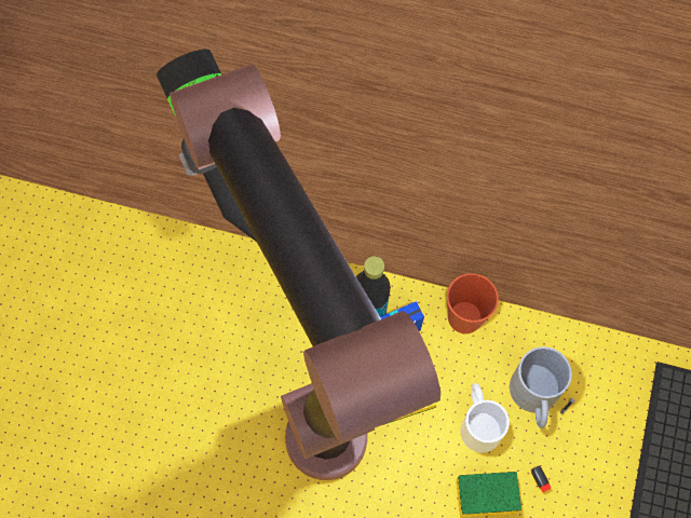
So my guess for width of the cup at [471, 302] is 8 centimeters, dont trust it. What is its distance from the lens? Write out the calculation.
True span ≈ 9.3 cm
Edge pixels: (448, 321), (489, 280)
Apparent span = √((489 - 448)² + (321 - 280)²) = 58 px
Focal length ≈ 1150 px
Distance from the camera = focal length · true span / apparent span = 1150 · 9.3 / 58 = 184.4 cm
